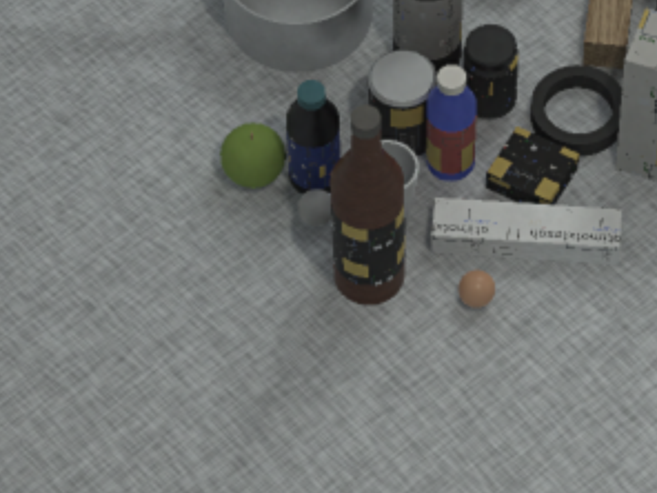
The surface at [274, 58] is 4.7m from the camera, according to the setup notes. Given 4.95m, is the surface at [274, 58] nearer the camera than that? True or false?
true
